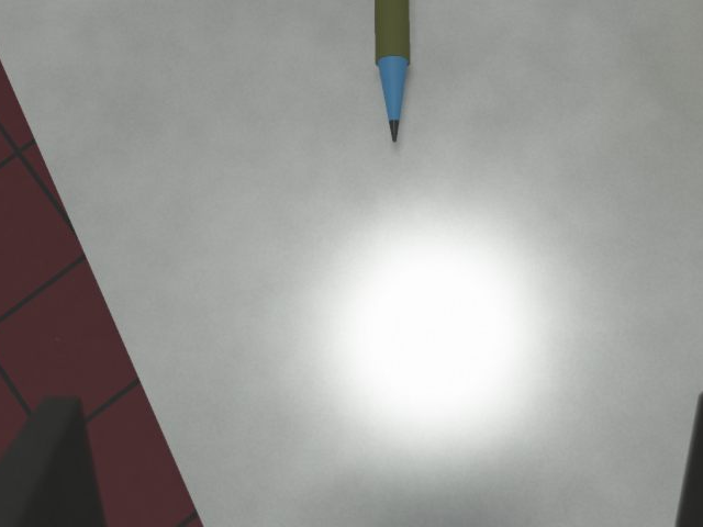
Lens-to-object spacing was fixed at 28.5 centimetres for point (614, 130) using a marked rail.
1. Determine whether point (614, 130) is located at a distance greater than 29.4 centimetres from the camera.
no
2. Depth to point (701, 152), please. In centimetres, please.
28.1 centimetres
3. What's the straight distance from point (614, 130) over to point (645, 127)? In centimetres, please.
1 centimetre
